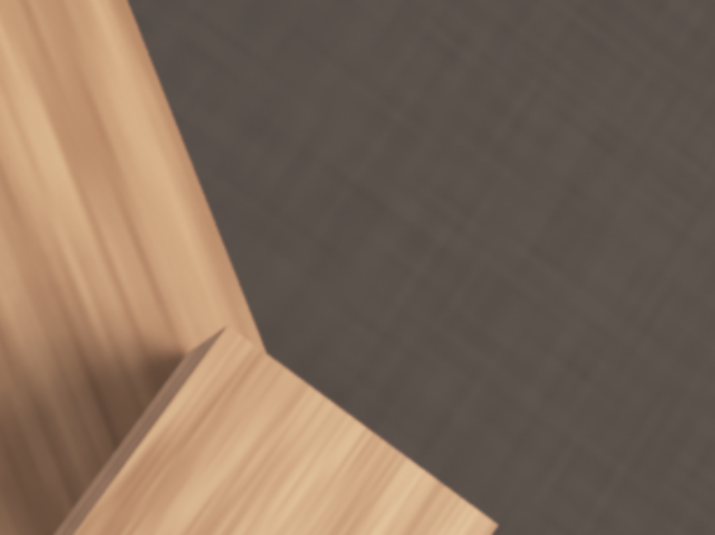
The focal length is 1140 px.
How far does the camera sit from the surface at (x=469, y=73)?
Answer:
24.7 cm
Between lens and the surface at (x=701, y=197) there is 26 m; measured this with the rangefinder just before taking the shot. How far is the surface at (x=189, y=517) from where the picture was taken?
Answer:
15.3 cm
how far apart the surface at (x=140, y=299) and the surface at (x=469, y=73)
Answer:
8.5 cm
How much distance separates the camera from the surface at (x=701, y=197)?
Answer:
Roughly 25.6 cm. The 26 m figure must have the wrong number or unit.
